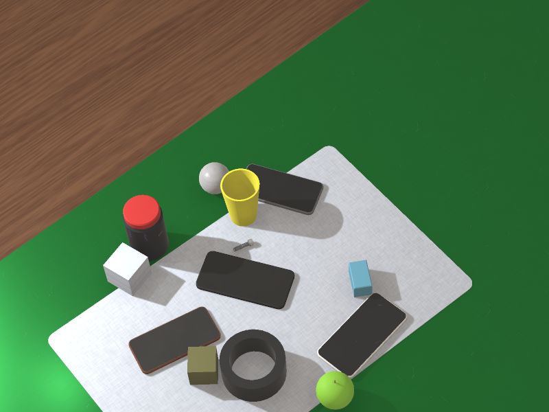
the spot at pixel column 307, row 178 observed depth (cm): 242
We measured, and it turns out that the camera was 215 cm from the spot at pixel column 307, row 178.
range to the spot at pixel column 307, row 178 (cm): 215
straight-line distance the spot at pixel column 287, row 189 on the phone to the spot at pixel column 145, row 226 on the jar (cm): 26
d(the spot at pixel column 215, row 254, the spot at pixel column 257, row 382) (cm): 25
